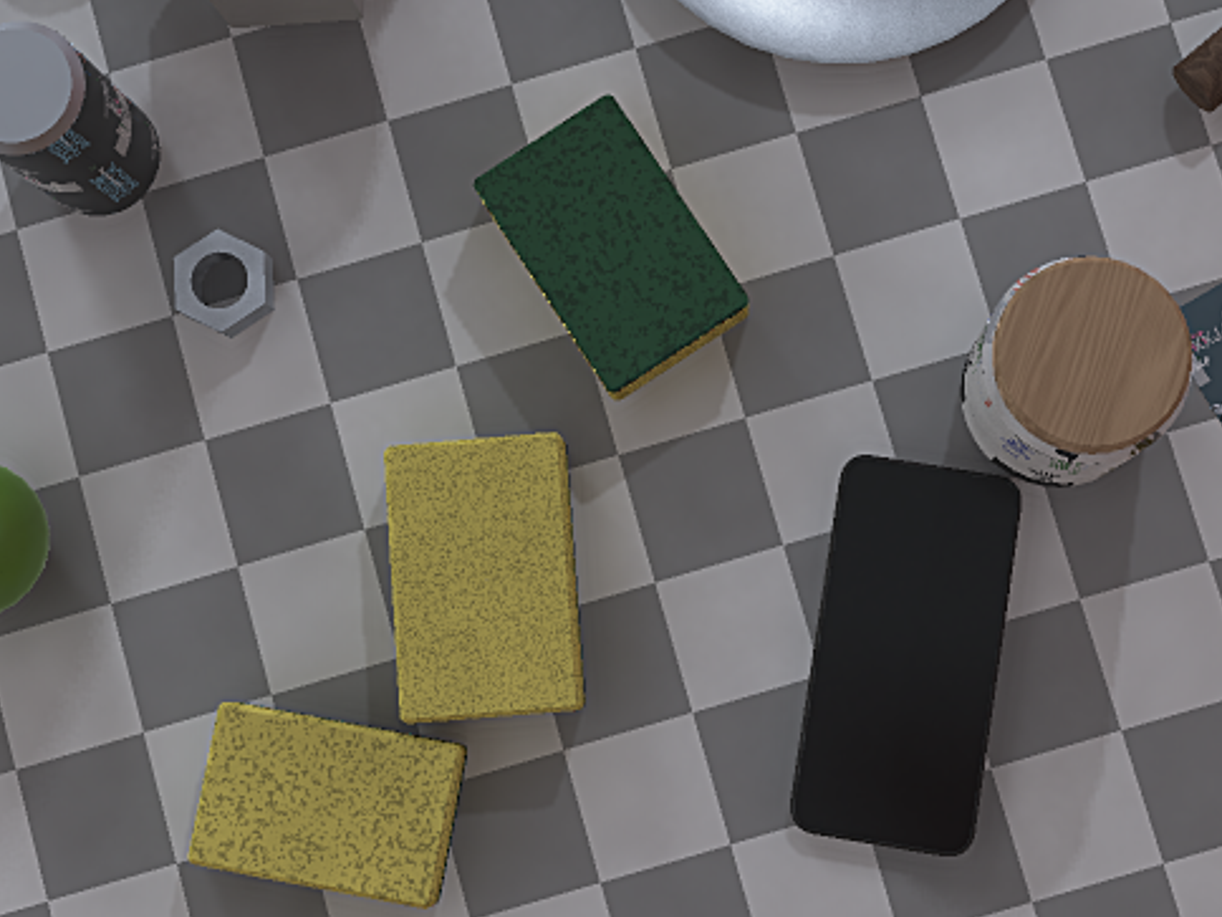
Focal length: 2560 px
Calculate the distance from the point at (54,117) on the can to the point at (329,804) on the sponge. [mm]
298mm
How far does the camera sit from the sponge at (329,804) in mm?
1040mm
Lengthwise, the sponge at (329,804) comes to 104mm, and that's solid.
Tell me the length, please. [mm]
104mm
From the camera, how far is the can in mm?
983mm
